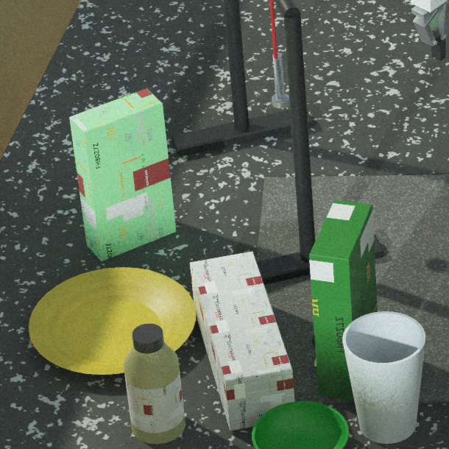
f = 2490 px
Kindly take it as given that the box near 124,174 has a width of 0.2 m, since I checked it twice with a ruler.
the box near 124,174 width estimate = 0.2 m
